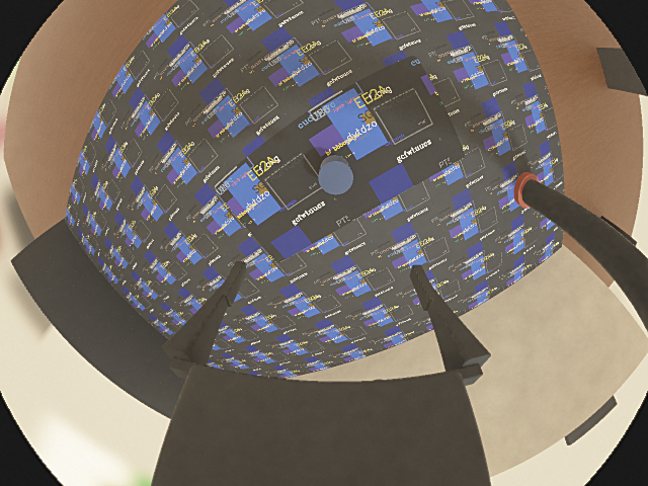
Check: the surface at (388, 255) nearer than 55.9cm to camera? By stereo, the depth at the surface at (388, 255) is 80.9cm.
no

